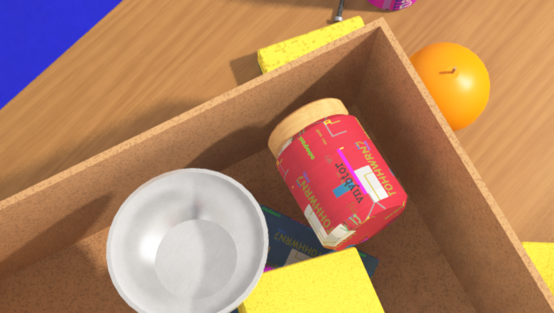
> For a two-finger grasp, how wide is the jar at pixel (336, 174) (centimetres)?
6.9 centimetres
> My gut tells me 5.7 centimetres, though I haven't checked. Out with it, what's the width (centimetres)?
6.9 centimetres
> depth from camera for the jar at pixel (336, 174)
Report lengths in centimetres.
53.5 centimetres
